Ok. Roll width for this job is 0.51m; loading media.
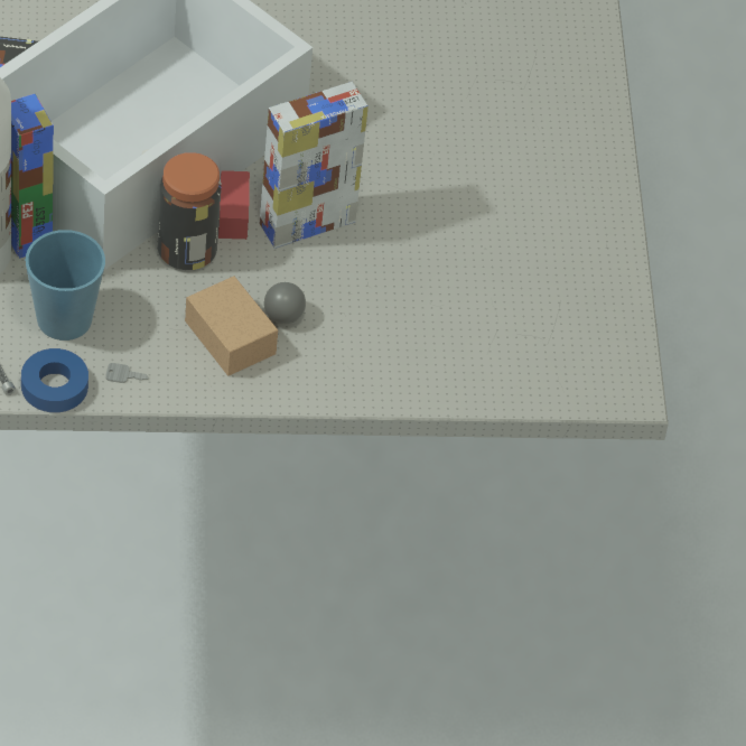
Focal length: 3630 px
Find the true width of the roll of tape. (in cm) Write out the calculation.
Depth ≈ 363.5 cm
Edges: (21, 380), (87, 380)
Span in pixels = 87 - 21 = 66 px
Physical span = depth × span in pixels / focal length = 363.5 × 66 / 3630 = 6.6 cm
